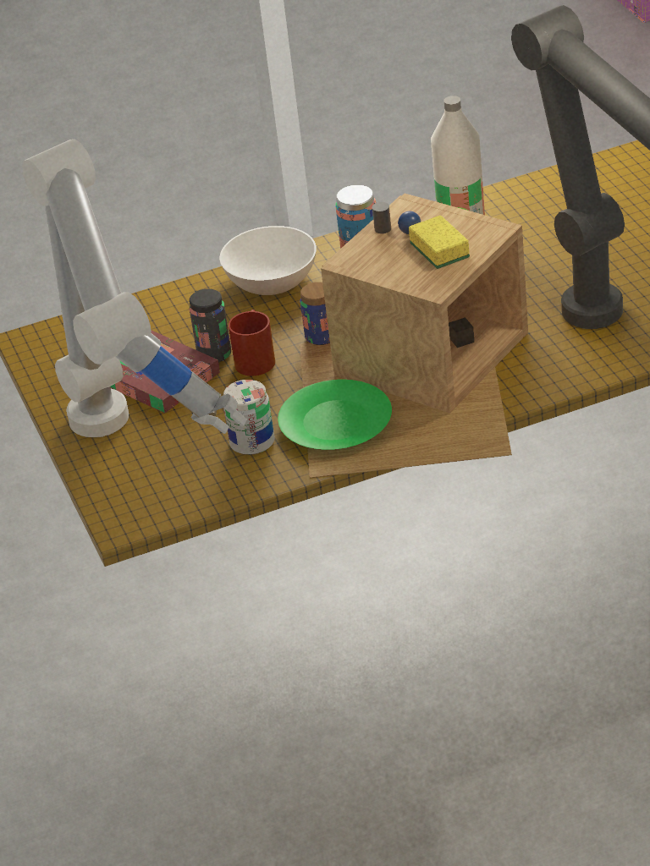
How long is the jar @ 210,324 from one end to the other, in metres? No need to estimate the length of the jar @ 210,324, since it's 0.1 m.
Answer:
The true length of the jar @ 210,324, not its pixel size, is 0.1 m.
